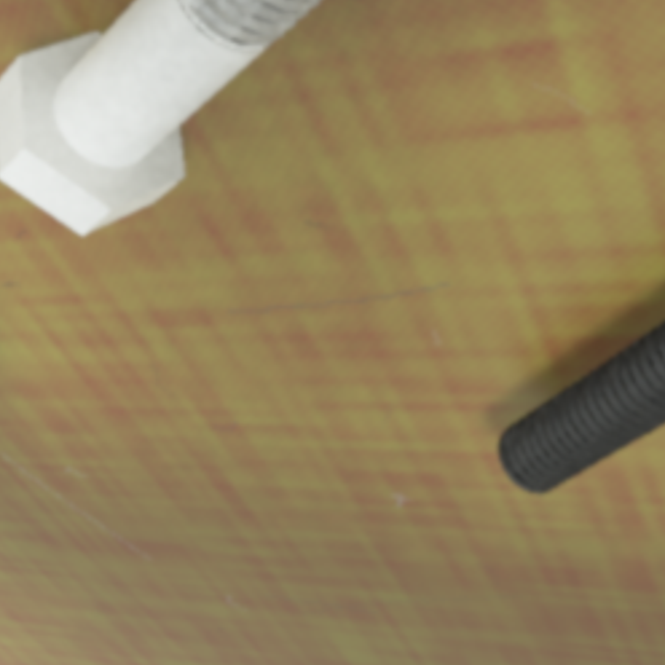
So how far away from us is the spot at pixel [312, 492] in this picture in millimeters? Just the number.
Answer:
164
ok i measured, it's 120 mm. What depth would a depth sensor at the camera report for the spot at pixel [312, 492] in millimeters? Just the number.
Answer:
120
